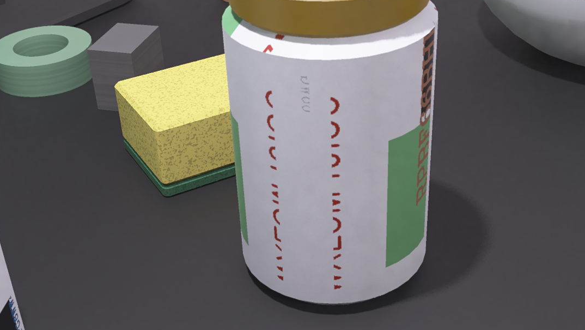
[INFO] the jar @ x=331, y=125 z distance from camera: 281 mm
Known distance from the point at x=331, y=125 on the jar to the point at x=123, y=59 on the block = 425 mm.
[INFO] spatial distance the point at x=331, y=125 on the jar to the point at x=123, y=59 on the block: 425 mm
